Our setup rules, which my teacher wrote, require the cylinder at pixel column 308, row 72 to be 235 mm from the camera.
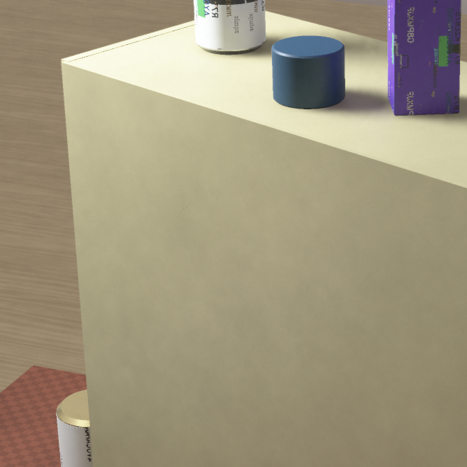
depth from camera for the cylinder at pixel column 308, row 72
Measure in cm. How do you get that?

Physical size ≈ 4.9 cm
Edge pixels: (272, 72), (344, 72)
Apparent size = 344 − 272 = 72 px
Focal length ≈ 1760 px
Distance = focal length × physical size / apparent size = 1760 × 4.9 / 72 = 119.8 cm
